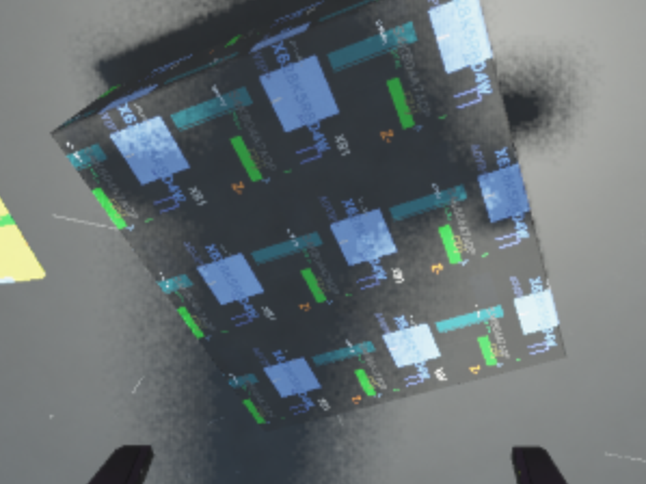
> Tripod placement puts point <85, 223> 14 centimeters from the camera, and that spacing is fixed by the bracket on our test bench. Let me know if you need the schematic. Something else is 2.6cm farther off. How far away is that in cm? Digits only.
16.6
